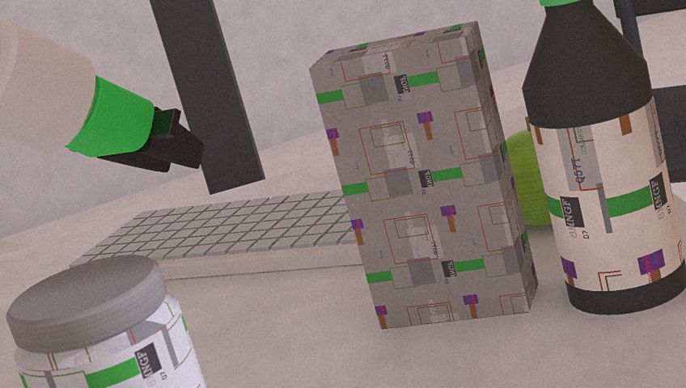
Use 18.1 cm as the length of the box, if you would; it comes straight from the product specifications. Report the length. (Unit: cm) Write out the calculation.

Actual size = 18.1 cm (your figure)
So the length is 18.1 cm.
